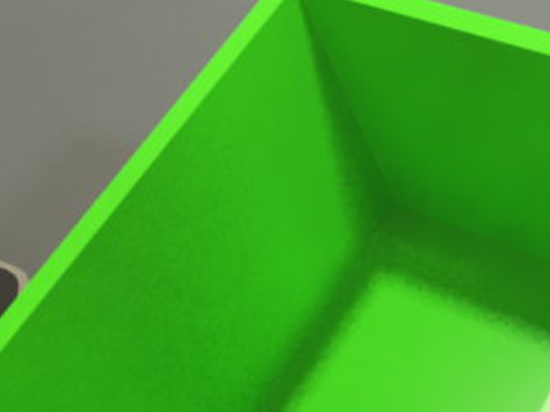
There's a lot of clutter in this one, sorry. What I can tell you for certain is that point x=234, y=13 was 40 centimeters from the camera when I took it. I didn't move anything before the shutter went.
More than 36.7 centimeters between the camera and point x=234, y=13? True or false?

true

